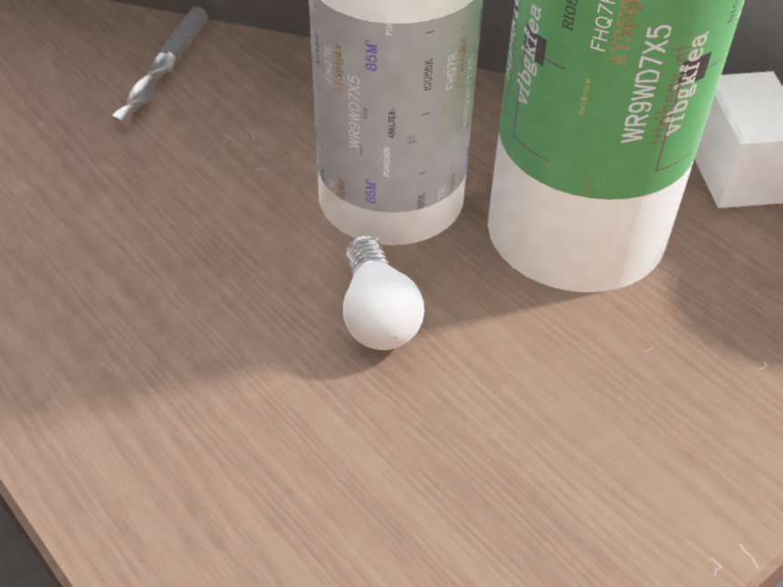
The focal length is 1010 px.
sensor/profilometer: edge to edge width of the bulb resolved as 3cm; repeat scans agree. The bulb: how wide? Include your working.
True size = 3.0 cm (from the question)
There's nothing to calculate: the width is 3.0 cm.
